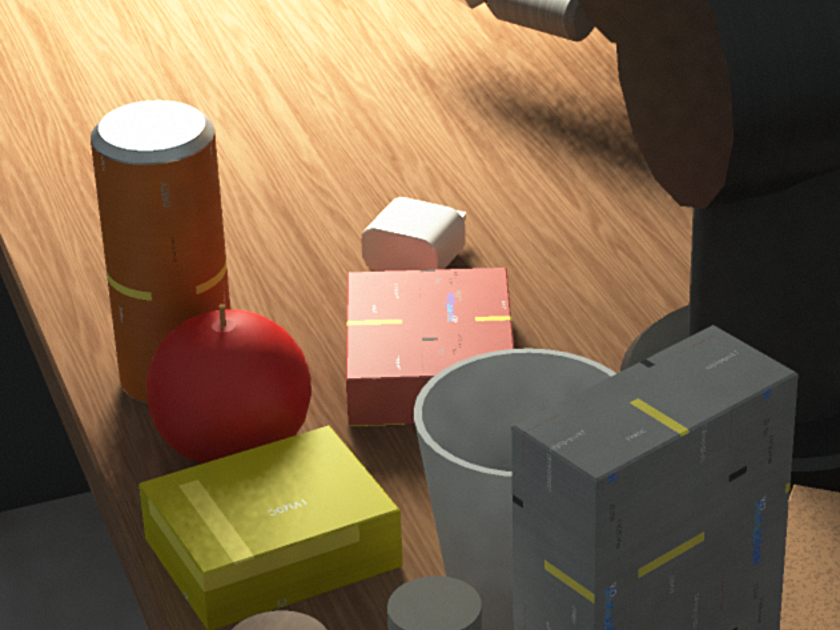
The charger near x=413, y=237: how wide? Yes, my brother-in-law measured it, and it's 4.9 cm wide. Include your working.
Actual size = 4.9 cm (given)
No estimate is needed, so the answer is 4.9 cm.
